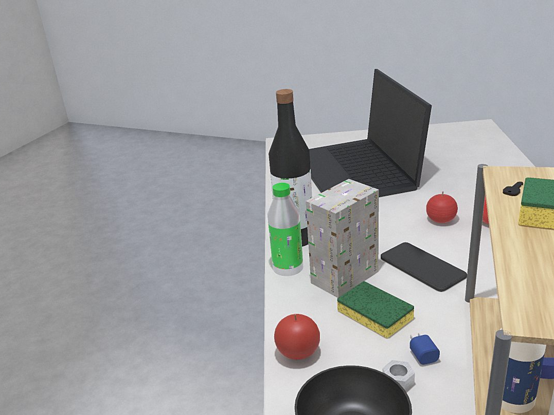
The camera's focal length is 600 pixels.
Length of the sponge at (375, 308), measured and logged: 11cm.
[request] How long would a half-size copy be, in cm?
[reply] 5.5cm
